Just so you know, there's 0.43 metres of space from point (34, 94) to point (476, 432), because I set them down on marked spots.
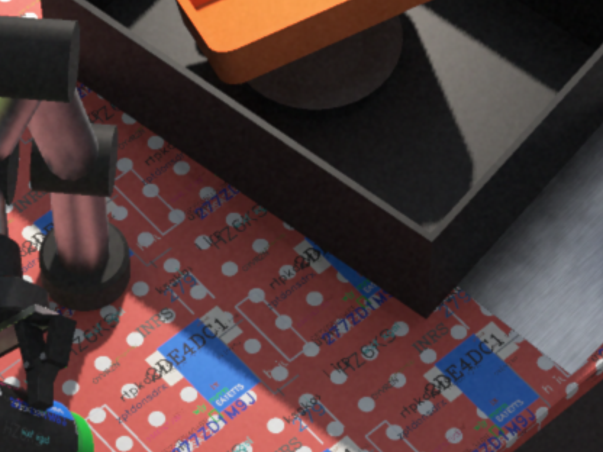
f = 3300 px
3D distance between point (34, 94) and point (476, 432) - 0.43 metres
